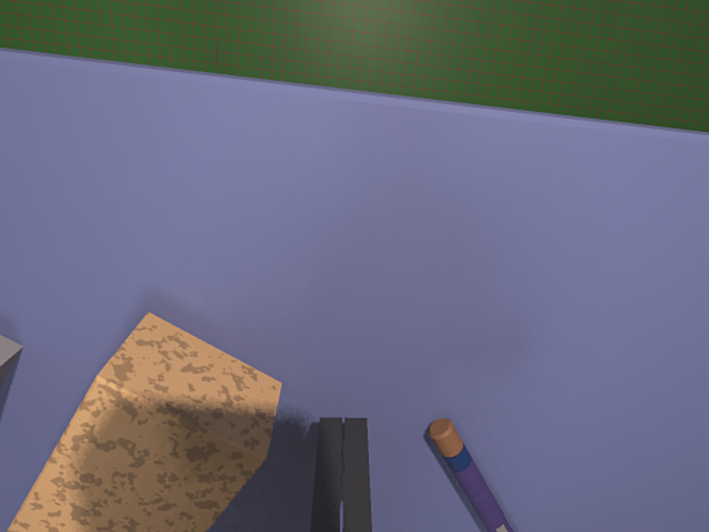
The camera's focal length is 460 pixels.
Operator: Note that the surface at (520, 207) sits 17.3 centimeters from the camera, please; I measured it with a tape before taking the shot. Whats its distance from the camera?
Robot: 17.3 centimeters
